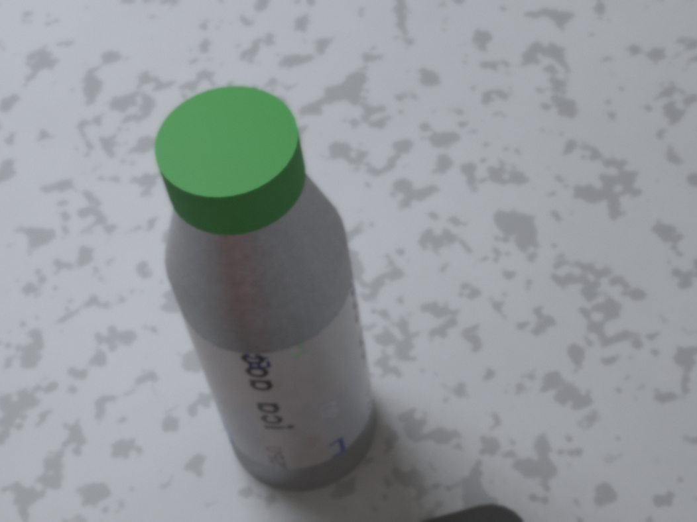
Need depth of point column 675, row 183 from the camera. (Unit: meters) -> 0.403
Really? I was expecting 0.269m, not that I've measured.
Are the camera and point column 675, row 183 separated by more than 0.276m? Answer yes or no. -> Yes.
